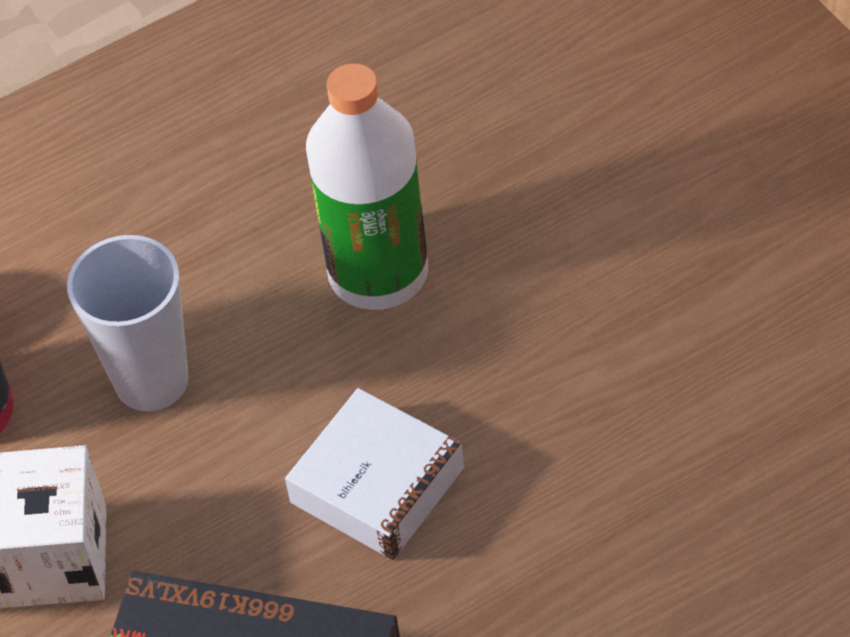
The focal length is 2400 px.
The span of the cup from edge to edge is 0.2 feet.
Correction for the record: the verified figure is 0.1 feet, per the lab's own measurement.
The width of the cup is 0.1 feet.
